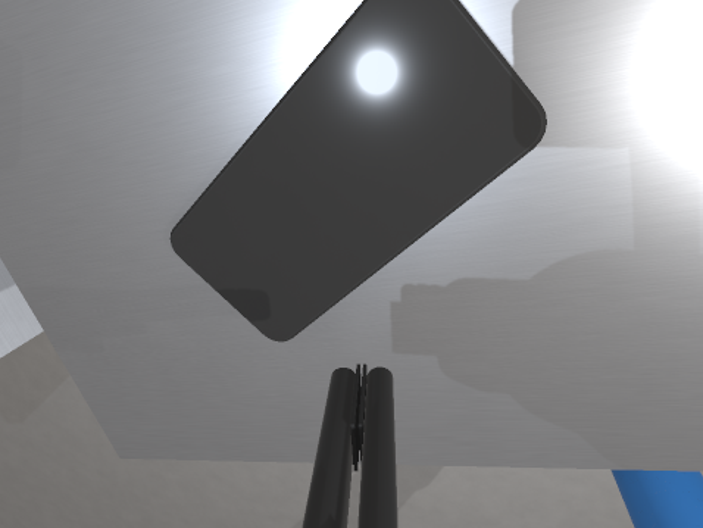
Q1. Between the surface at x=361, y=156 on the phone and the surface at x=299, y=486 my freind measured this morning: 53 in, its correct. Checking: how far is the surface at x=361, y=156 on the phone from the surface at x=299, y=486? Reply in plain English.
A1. I get 53 in.

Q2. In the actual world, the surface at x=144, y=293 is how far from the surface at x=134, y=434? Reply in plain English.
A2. 4 in

